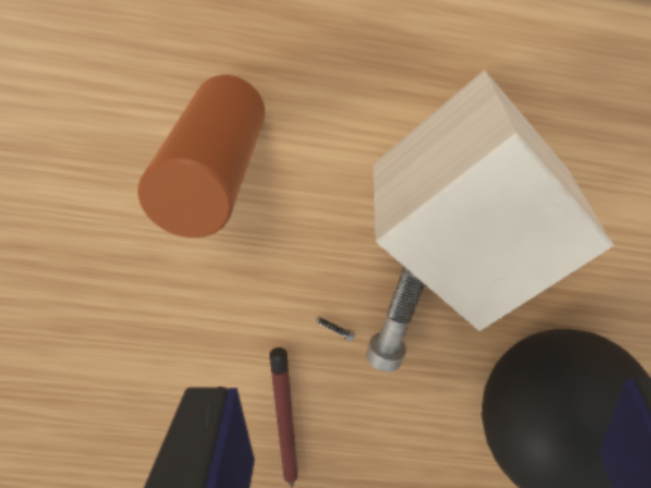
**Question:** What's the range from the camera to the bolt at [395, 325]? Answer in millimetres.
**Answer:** Approximately 222 millimeters.

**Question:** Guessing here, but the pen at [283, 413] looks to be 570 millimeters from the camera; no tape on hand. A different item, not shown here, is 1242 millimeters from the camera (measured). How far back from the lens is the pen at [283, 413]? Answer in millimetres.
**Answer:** Close to 264 millimeters.

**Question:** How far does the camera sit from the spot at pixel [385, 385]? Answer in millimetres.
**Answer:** Approximately 261 millimeters.

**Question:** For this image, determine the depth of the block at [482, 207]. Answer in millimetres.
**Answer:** That's 149 millimeters.

